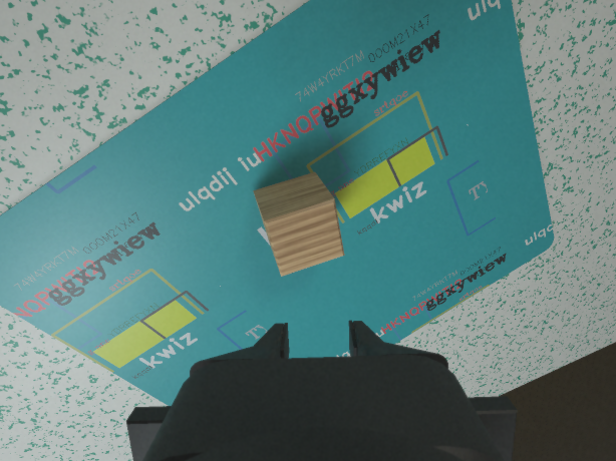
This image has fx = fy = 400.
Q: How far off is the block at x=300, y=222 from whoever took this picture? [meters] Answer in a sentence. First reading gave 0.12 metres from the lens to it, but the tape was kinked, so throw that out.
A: The z-distance from the camera to the block at x=300, y=222 is 0.194 metres.
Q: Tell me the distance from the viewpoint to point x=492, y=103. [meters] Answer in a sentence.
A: The range from the camera to point x=492, y=103 is 0.231 metres.
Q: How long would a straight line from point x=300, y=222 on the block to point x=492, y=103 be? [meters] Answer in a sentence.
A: The segment joining point x=300, y=222 on the block and point x=492, y=103 has a length of 0.137 metres.
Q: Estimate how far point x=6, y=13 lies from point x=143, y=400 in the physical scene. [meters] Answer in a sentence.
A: Taking depth into account, point x=143, y=400 and point x=6, y=13 are 0.24 metres apart.
